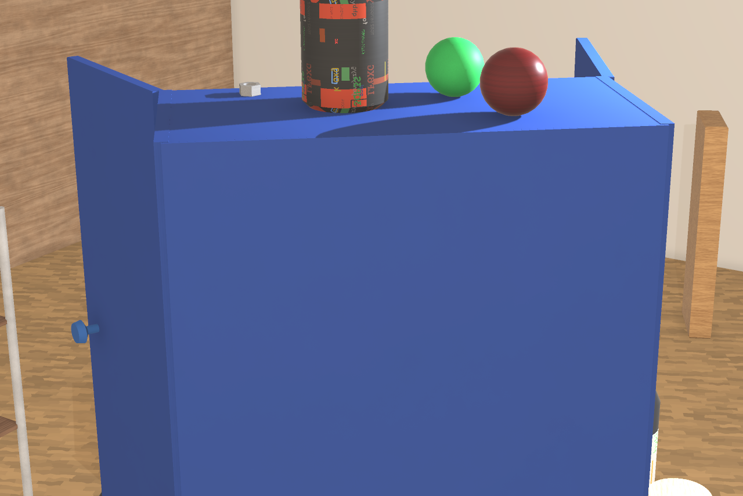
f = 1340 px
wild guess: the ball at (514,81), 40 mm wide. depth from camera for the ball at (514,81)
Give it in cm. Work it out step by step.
Actual span ≈ 6.0 cm
Endpoints: (479, 81), (547, 81)
Span in pixels = 547 - 479 = 68 px
Depth = focal length × actual span / span in pixels = 1340 × 6.0 / 68 = 118.2 cm
